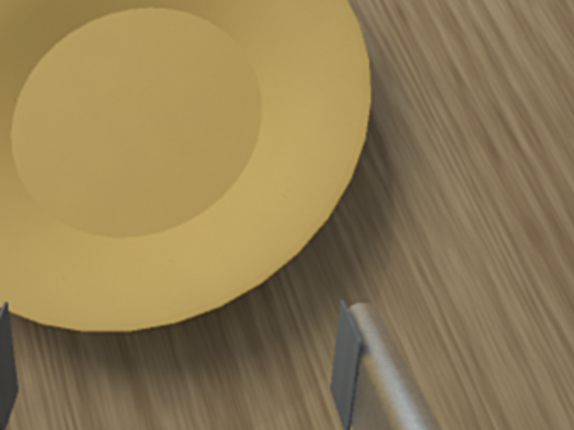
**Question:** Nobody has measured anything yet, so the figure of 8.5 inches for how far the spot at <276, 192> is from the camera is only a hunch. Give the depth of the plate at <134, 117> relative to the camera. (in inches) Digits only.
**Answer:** 10.2

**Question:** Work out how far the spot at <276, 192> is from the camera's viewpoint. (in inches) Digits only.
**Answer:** 9.4

